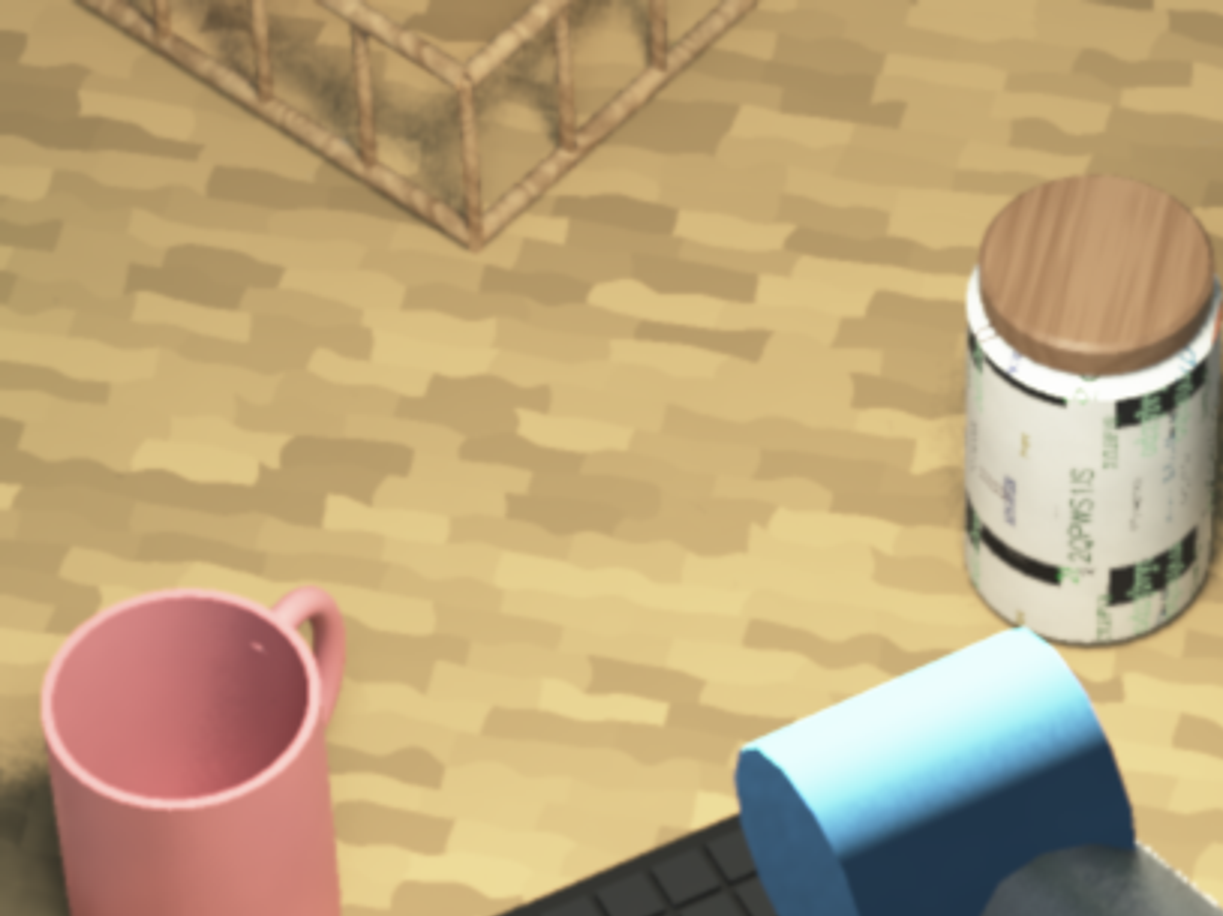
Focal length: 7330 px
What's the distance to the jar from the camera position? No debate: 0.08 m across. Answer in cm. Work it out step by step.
Real size: about 8.0 cm (given)
Edge pixels: (965, 404), (1214, 412)
Apparent size = sqrt((1214 - 965)^2 + (412 - 404)^2) = 249 px
Distance from the camera = focal length * real size / apparent size = 7330 * 8.0 / 249 = 235.5 cm
